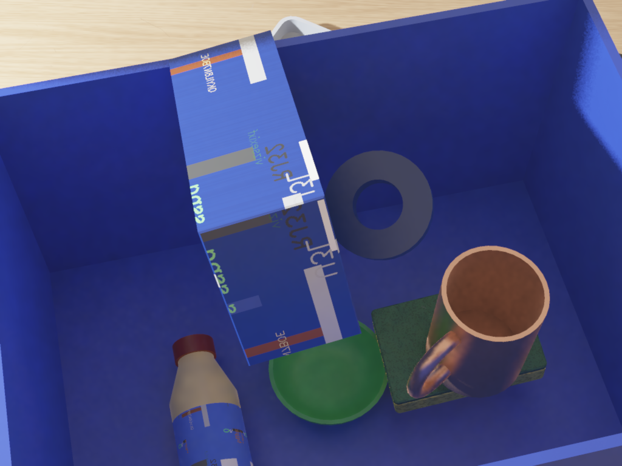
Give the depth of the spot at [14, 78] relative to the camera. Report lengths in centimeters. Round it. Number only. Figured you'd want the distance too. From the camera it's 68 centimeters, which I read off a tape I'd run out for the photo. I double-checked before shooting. 68
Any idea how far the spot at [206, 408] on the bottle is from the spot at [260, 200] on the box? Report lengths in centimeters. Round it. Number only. 17
